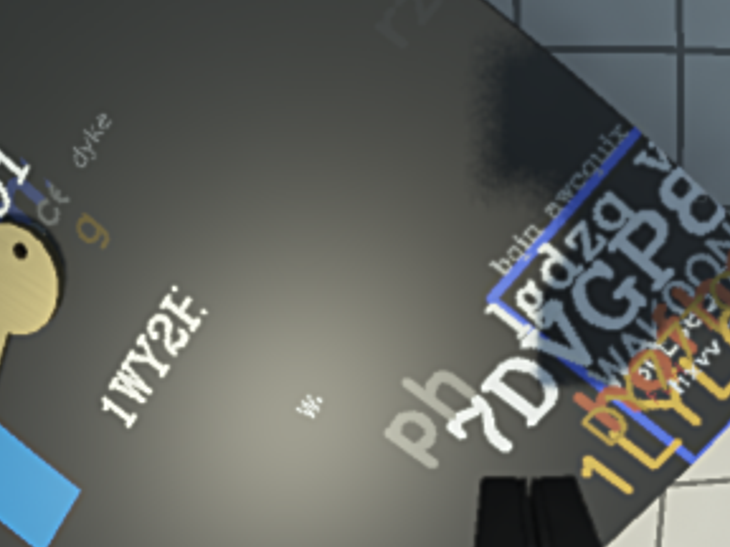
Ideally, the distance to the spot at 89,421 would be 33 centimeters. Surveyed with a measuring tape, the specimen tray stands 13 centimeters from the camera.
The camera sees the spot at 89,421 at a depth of 17.3 centimeters.
